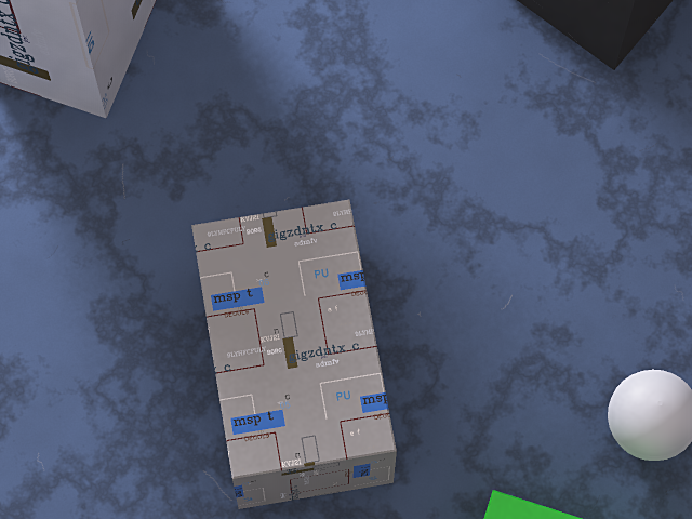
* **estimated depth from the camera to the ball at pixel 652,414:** 99.9 cm
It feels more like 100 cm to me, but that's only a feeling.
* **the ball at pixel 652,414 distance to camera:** 99.9 cm
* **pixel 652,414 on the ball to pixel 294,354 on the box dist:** 16.7 cm
